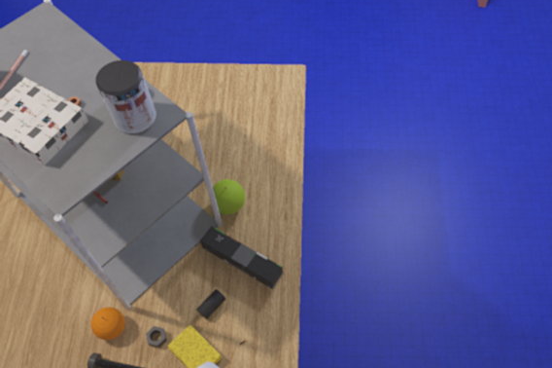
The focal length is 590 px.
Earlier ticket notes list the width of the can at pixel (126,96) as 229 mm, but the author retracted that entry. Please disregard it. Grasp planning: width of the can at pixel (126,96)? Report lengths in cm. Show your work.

Depth ~ 96.4 cm
Opposite edges: (106, 106), (145, 87)
Size in the image = sqrt((145 - 106)**2 + (106 - 87)**2) = 43 px
True size = depth * size in the image / focal length = 96.4 * 43 / 590 = 7.0 cm
